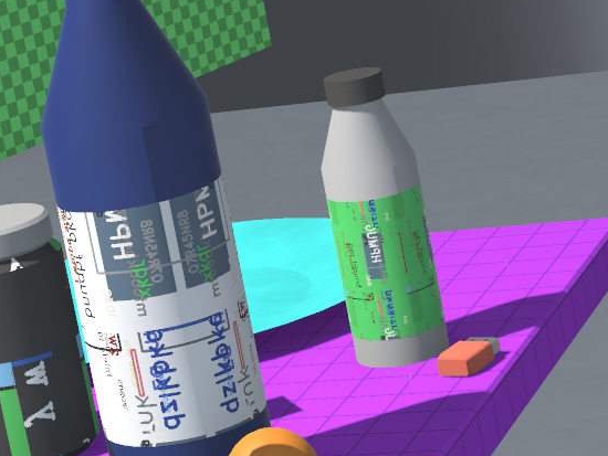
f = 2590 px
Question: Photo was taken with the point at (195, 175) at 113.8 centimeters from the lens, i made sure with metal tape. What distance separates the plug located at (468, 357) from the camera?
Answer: The range from the camera to the plug located at (468, 357) is 130.1 centimeters.

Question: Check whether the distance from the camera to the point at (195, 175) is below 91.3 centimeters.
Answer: No.

